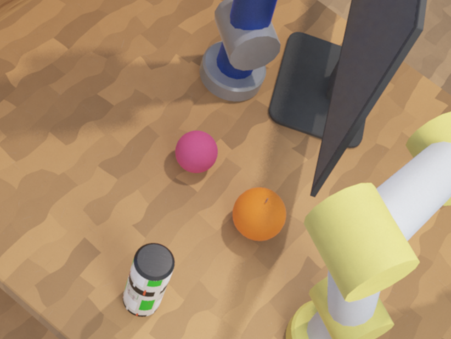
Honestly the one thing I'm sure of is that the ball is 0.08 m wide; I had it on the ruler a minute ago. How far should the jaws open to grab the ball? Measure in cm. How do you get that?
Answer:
Physical size = 8.0 cm (your figure)
No estimate is needed, so the answer is 8.0 cm.
